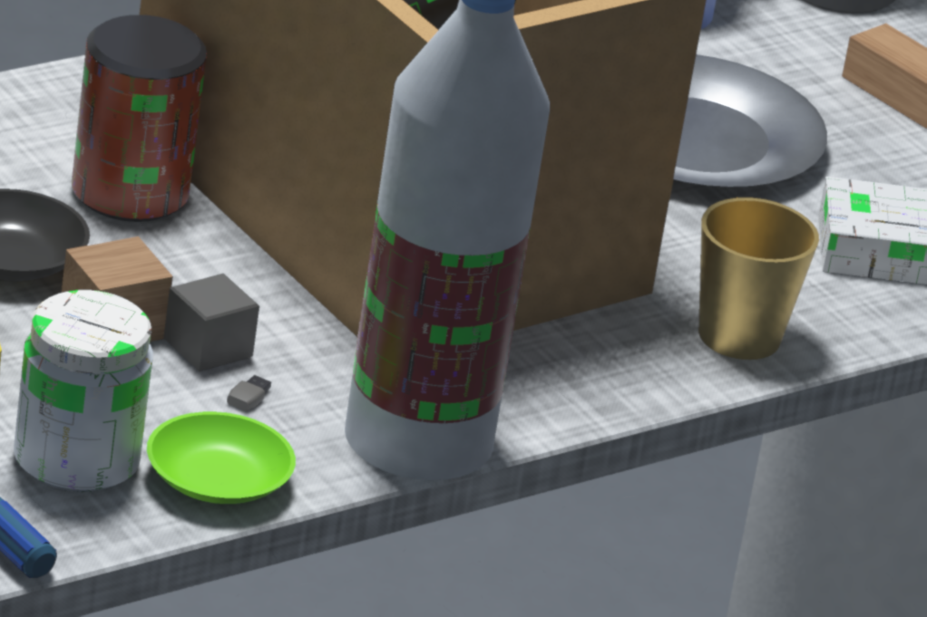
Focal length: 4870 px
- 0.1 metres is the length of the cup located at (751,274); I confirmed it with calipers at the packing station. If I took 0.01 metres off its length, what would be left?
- 0.09 metres
